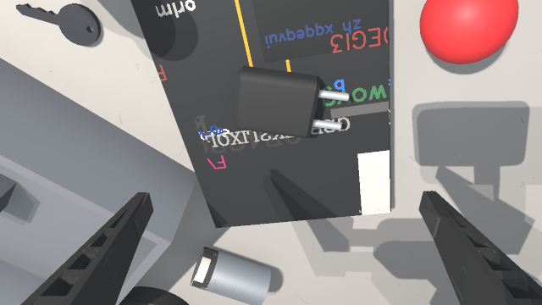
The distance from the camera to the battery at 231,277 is 291 mm.
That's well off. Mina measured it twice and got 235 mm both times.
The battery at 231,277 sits 235 mm from the camera.
